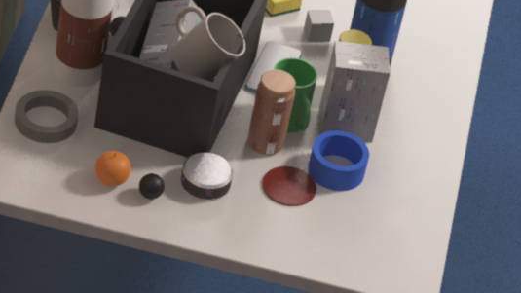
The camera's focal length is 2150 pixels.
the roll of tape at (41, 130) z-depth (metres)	3.61
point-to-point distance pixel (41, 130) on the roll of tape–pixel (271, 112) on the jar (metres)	0.39
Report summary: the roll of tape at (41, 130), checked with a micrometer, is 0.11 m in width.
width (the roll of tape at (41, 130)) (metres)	0.11
